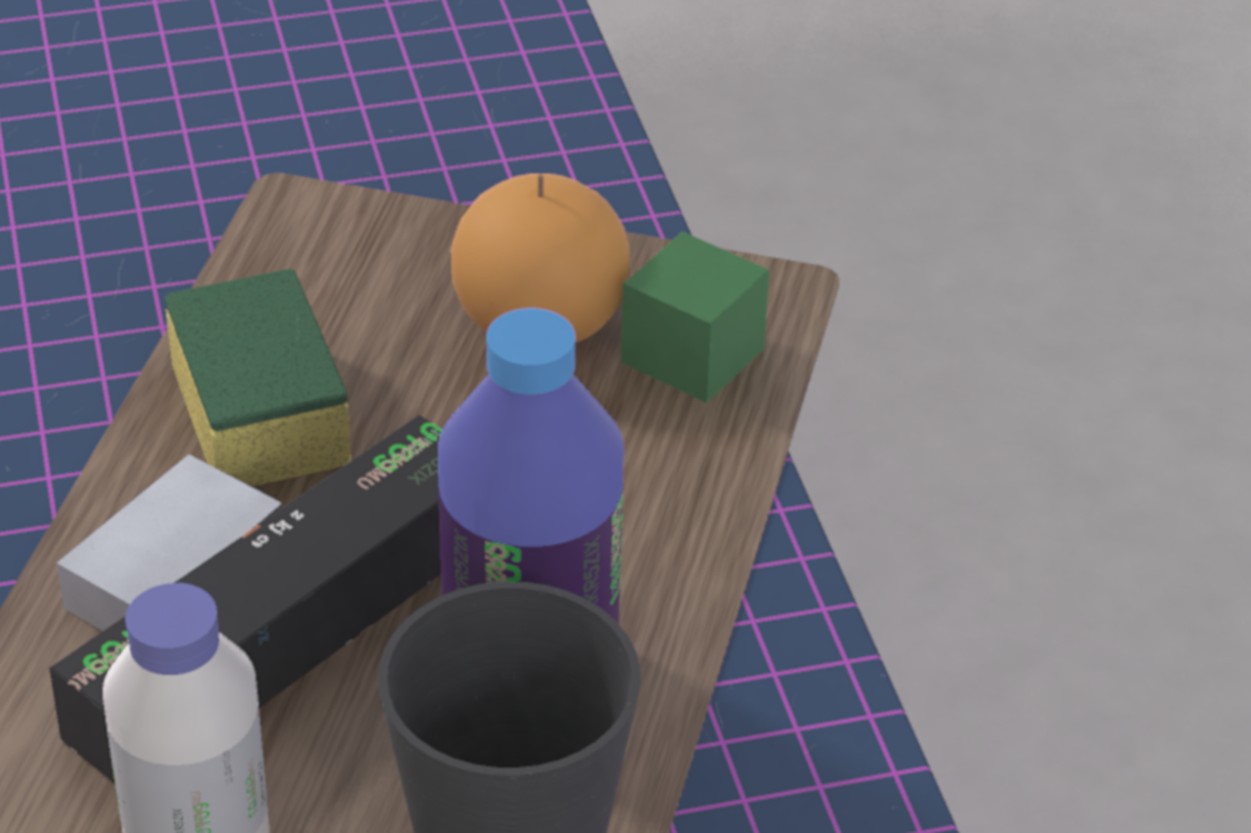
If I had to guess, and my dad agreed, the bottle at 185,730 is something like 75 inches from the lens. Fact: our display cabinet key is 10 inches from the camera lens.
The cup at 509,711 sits 38 inches from the camera.
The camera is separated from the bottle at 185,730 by 36 inches.
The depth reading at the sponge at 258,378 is 44 inches.
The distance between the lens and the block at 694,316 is 45 inches.
